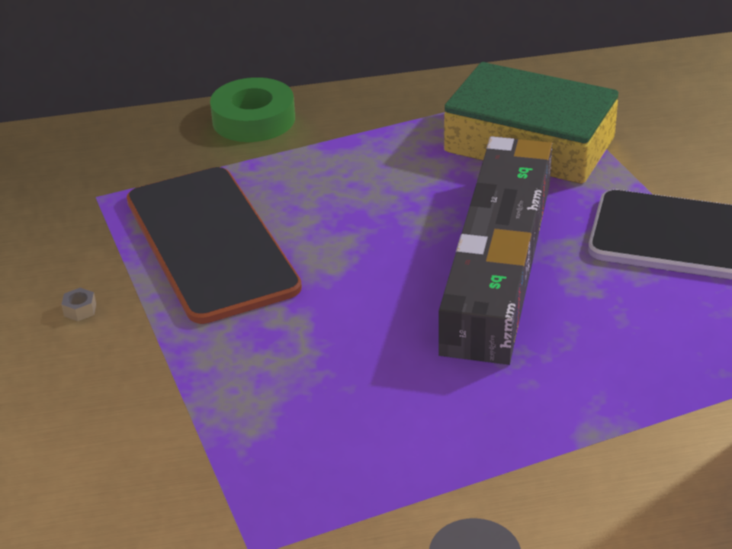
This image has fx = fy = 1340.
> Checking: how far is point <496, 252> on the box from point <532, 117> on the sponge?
About 158 millimeters.
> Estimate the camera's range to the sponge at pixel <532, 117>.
About 955 millimeters.
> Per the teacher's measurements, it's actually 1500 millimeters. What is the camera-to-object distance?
1500 millimeters.
